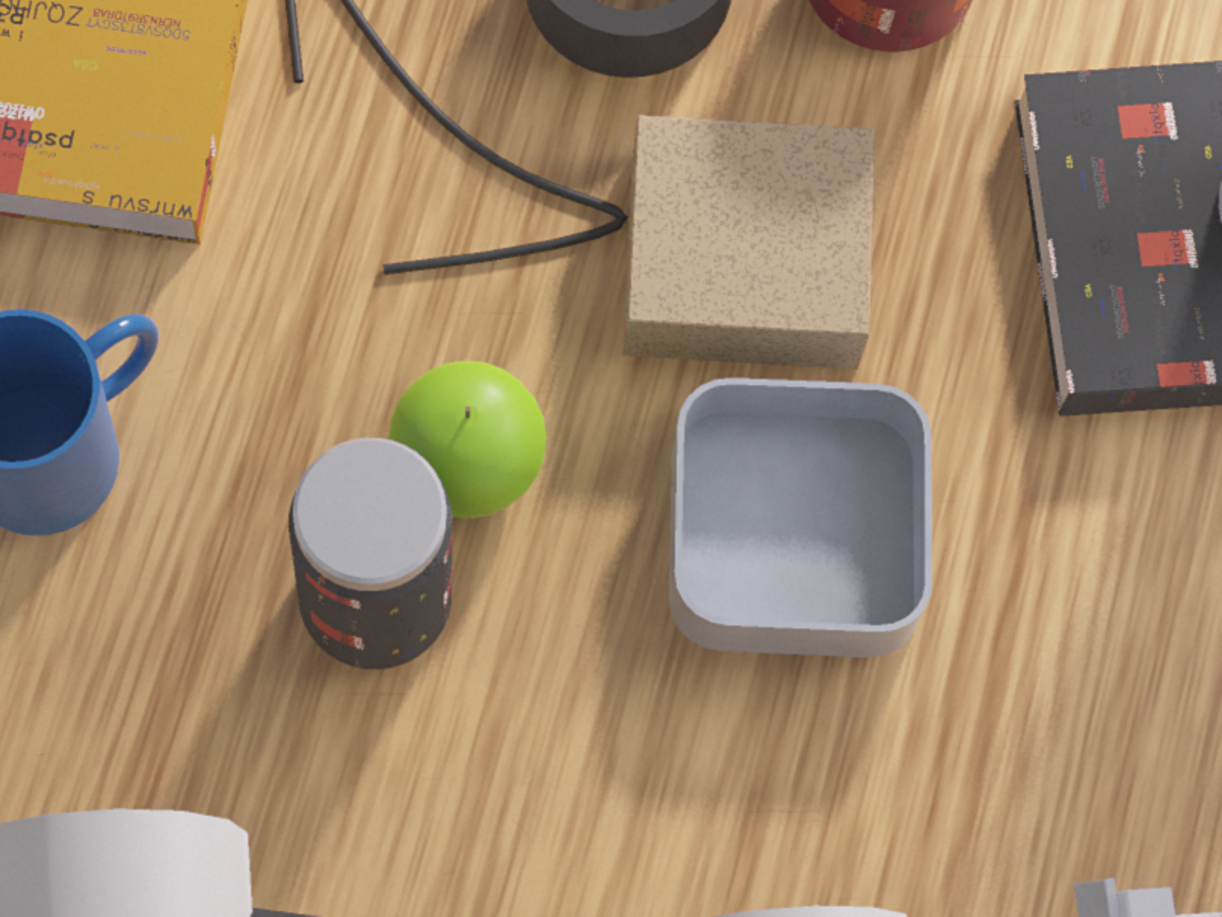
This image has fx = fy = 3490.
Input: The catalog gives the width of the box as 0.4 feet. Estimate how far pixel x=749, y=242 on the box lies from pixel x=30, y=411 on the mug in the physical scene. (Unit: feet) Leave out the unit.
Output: 1.2
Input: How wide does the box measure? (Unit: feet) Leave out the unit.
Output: 0.4
